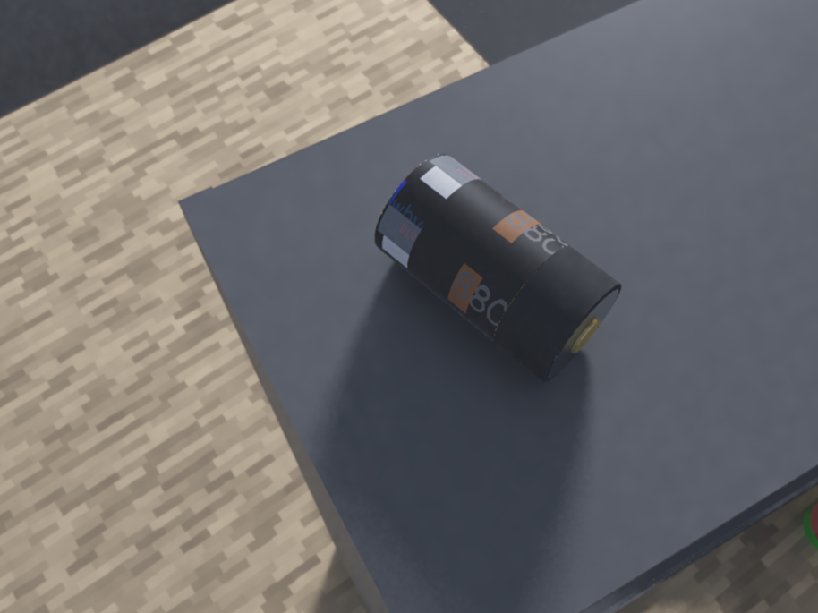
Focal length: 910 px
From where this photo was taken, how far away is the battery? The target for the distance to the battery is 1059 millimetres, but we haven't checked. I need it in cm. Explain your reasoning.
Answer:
Physical span ≈ 3.2 cm
Edge pixels: (456, 312), (528, 216)
Span in the image = √((528 − 456)² + (312 − 216)²) = 120 px
Distance = focal length × physical span / span in the image = 910 × 3.2 / 120 = 24.3 cm
